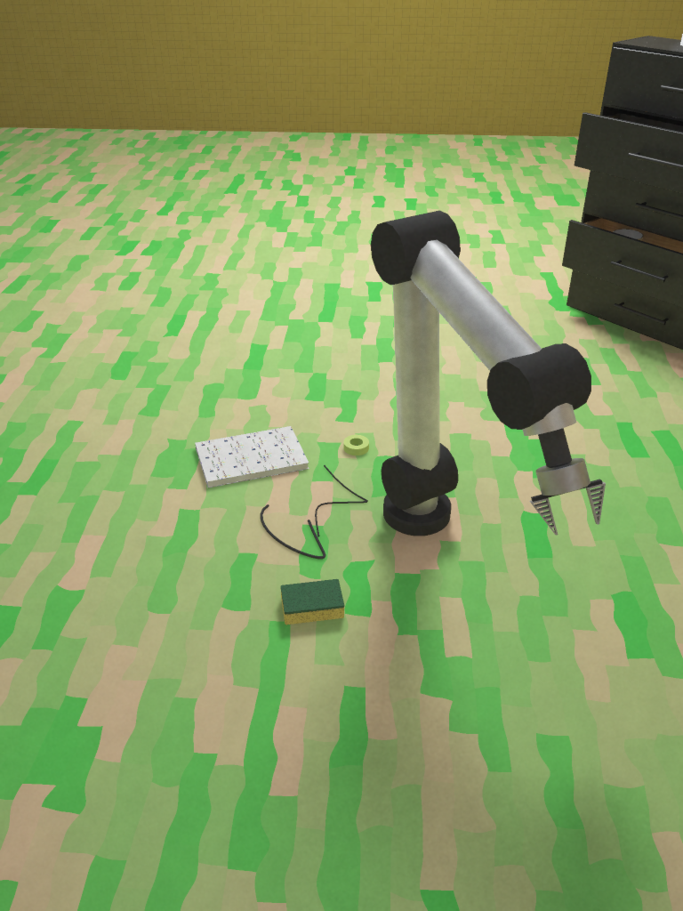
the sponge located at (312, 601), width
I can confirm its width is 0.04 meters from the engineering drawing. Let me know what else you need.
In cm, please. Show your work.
True size = 4.0 cm (from the question)
No estimate is needed, so the answer is 4.0 cm.
